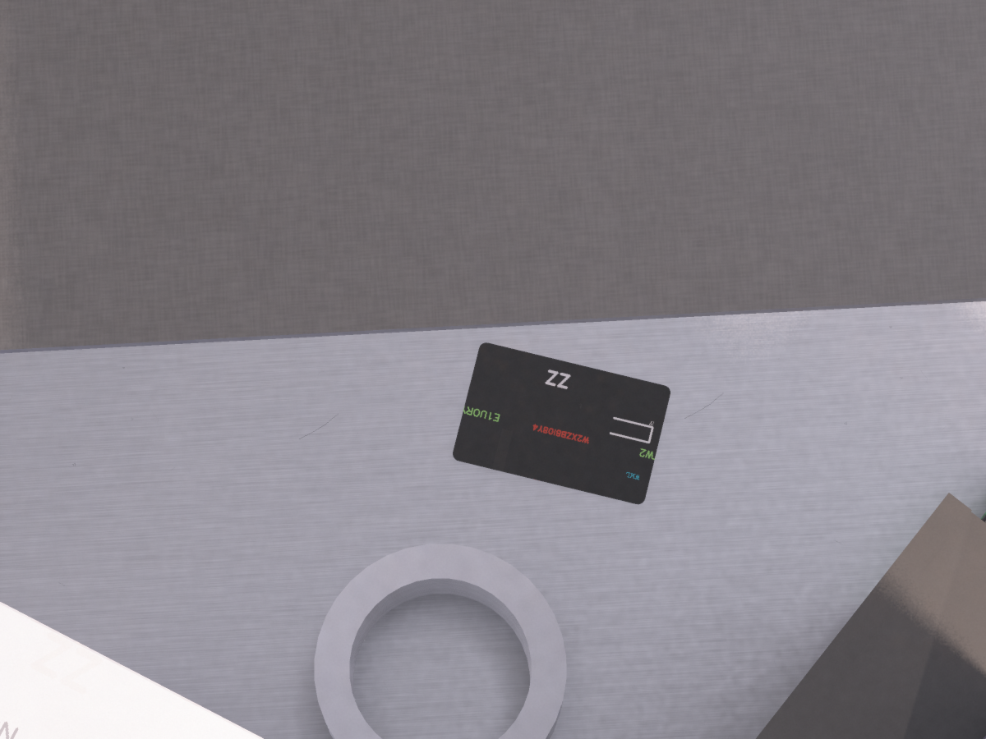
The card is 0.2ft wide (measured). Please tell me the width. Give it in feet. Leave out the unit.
0.2

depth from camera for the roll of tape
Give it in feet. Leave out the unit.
5.6

